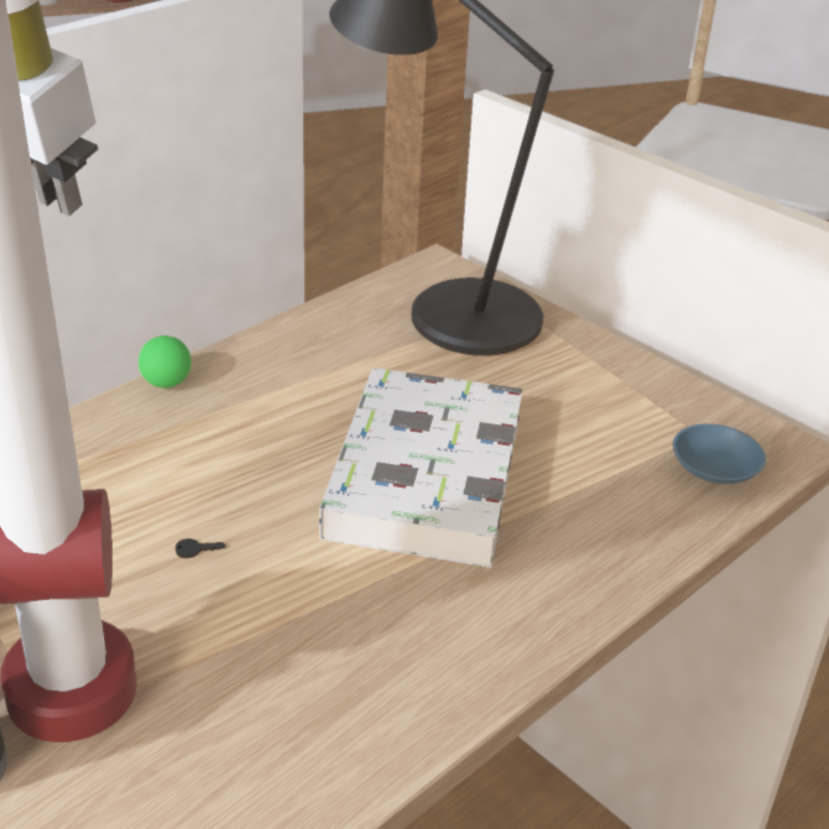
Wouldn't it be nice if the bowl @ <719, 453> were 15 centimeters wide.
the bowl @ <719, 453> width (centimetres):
8.5
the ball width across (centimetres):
5.2
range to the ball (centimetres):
121.5
